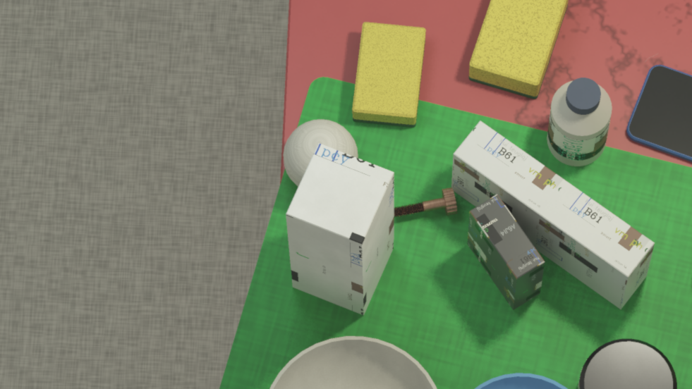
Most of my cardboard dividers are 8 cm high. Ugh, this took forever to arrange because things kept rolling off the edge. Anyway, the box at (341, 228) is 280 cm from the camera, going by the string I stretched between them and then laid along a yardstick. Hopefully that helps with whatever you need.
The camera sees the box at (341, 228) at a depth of 280 cm.
